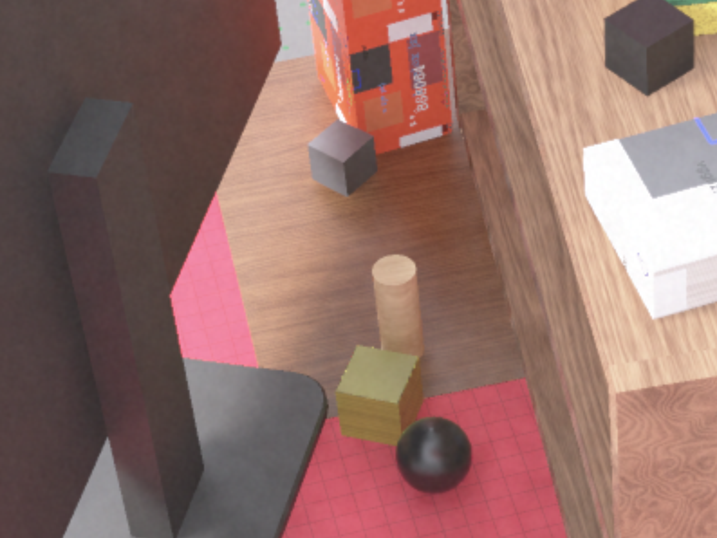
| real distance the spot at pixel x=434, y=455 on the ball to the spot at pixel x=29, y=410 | 25.4 centimetres |
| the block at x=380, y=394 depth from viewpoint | 148.9 centimetres |
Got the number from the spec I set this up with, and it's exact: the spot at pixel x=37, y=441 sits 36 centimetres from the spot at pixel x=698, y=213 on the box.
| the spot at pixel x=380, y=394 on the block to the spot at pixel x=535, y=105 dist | 27.2 centimetres |
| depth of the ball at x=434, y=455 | 147 centimetres |
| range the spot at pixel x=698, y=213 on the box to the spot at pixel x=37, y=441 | 36 centimetres |
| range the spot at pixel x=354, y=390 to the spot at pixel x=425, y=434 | 5.7 centimetres |
